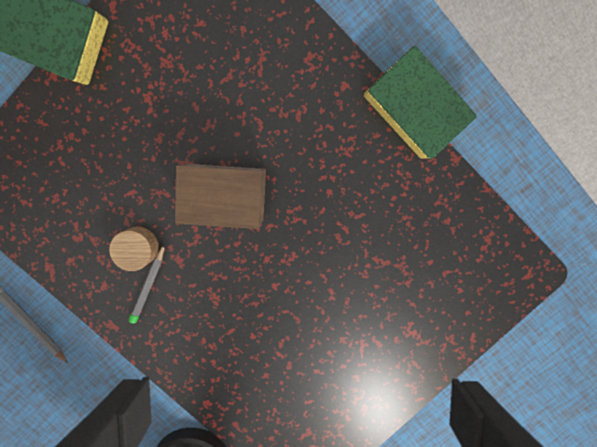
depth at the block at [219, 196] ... 38.2 cm
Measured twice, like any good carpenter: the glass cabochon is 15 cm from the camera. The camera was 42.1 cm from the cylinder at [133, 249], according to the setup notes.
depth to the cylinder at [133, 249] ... 42.1 cm
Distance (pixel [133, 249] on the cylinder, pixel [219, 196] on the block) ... 11 cm
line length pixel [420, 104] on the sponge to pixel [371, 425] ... 34.2 cm
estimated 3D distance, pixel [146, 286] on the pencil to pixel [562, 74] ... 115.2 cm
